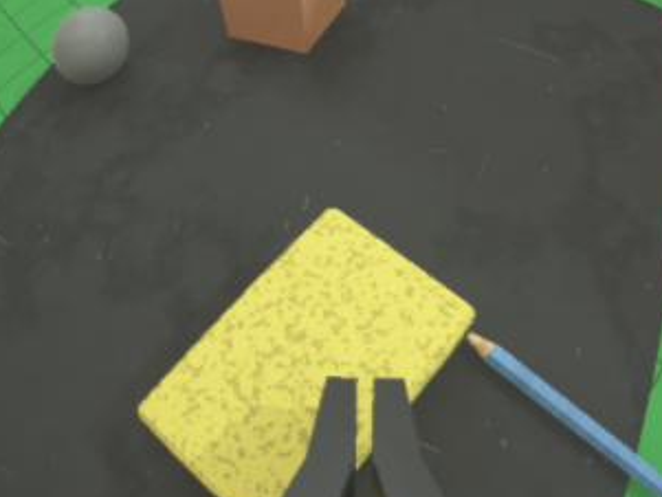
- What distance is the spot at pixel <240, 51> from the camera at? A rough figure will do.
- approx. 9 inches
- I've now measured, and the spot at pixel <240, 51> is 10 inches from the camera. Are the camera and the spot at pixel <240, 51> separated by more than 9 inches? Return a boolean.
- true
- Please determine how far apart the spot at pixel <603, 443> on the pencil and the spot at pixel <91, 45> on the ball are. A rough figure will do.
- approx. 11 inches
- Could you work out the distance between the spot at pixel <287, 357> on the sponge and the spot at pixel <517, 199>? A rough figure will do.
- approx. 5 inches
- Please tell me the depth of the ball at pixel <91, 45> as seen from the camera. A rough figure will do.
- approx. 9 inches
